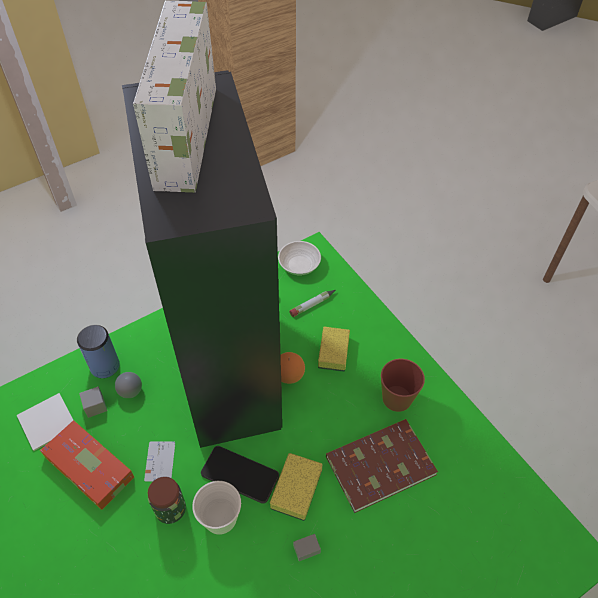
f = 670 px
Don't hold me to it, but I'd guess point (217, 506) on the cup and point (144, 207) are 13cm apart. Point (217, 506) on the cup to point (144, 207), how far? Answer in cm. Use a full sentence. Going straight from point (217, 506) on the cup to point (144, 207) covers 67cm.
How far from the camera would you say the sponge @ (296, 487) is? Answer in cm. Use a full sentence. Relative to the camera, the sponge @ (296, 487) sits at a depth of 131cm.
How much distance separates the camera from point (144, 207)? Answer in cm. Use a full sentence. The camera sees point (144, 207) at a depth of 92cm.
